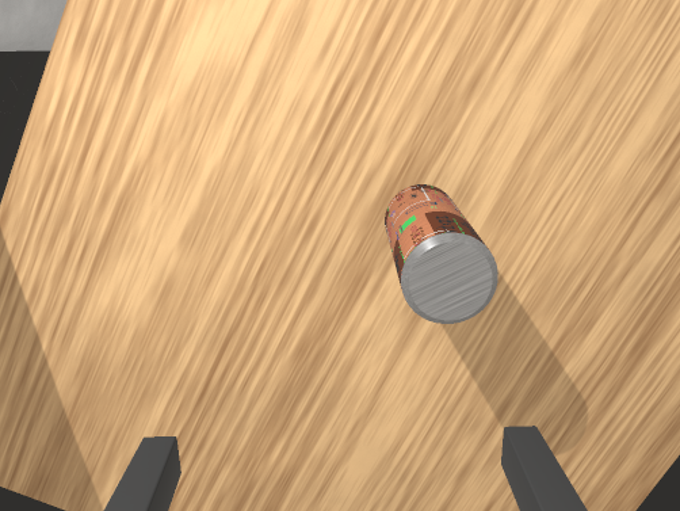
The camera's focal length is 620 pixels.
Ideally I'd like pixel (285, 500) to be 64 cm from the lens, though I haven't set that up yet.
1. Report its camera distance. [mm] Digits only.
541
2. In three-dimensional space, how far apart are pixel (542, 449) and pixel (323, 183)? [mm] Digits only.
336
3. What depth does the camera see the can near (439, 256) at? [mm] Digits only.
329
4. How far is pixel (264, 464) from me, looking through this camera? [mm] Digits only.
529
